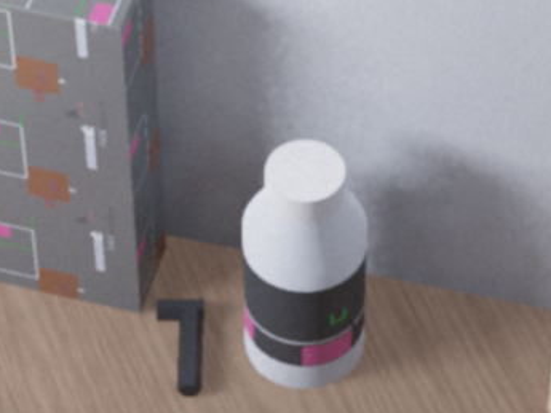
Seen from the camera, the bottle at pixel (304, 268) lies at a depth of 110.3 centimeters.
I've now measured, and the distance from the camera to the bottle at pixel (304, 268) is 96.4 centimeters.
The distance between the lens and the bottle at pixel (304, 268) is 96.4 centimeters.
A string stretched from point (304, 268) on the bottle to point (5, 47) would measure 12.3 centimeters.
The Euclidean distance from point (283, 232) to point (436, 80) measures 7.1 centimeters.
